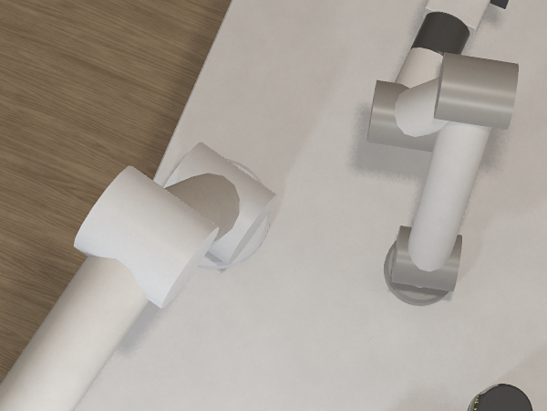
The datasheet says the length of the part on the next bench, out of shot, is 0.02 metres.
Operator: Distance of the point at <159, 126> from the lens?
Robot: Approximately 3.35 metres.
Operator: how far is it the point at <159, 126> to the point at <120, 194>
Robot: Approximately 1.31 metres.
